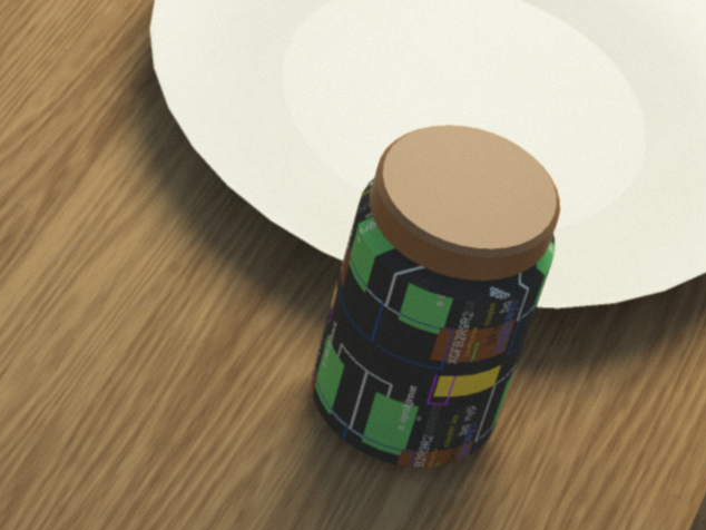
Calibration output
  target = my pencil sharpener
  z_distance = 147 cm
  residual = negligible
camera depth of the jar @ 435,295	89 cm.
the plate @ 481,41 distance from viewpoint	113 cm.
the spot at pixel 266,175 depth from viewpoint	103 cm.
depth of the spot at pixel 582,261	103 cm.
